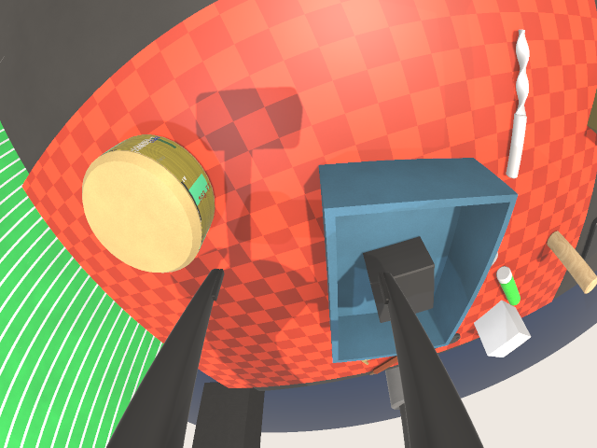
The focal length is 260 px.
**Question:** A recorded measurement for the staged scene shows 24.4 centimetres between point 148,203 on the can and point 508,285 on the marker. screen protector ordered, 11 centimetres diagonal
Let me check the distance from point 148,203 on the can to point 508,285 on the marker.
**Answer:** 24.4 centimetres

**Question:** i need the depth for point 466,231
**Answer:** 12.5 centimetres

